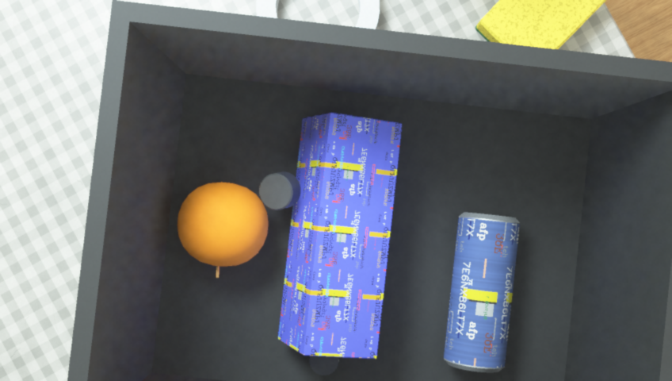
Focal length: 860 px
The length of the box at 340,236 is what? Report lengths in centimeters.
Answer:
around 19.6 cm
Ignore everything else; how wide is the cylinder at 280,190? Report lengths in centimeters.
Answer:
around 3.5 cm
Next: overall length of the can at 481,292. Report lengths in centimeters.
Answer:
around 13.2 cm
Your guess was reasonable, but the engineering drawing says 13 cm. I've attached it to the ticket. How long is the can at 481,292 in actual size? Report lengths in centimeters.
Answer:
13 cm
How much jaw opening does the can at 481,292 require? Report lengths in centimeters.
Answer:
around 5.1 cm
